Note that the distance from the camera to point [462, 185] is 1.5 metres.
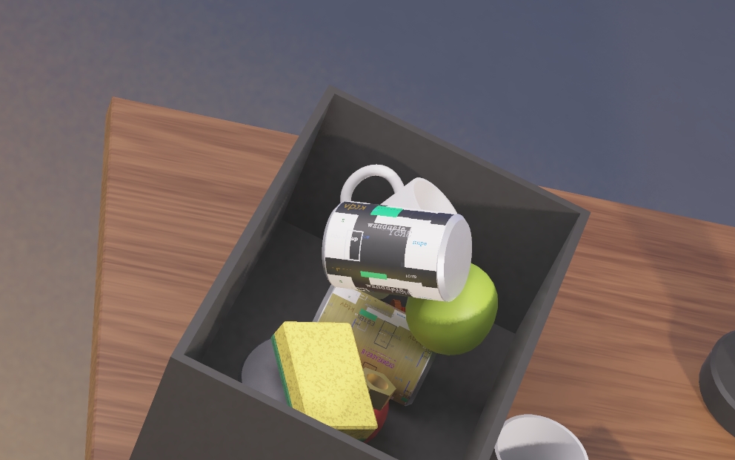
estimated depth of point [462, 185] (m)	1.5
